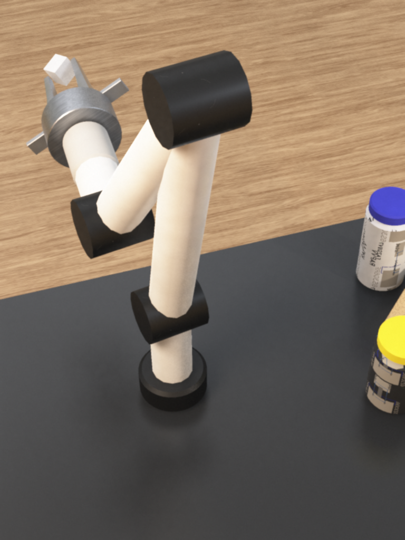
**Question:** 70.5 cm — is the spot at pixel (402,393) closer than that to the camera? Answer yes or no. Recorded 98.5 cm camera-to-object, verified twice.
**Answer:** no

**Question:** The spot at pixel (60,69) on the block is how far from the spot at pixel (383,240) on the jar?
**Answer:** 41.5 cm

